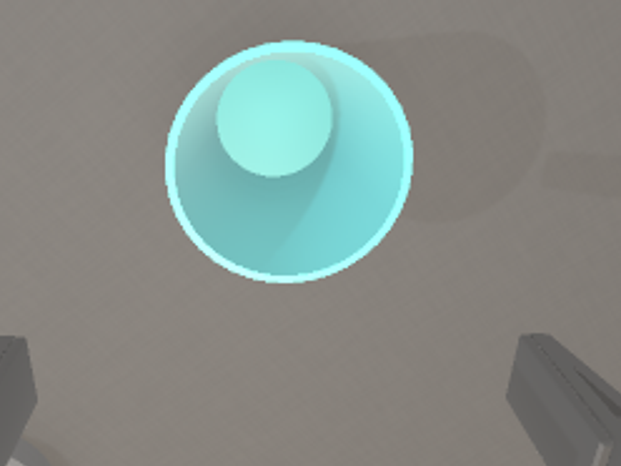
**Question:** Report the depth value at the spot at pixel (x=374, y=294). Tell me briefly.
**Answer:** That's 34.1 centimetres.

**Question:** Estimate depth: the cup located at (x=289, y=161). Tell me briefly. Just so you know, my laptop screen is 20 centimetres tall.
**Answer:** I'd estimate 30.2 centimetres.

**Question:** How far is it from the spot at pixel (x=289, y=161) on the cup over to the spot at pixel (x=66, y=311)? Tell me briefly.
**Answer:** Roughly 14.7 centimetres.

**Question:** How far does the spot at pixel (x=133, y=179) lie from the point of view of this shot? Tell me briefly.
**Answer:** Roughly 29.9 centimetres from the viewpoint.

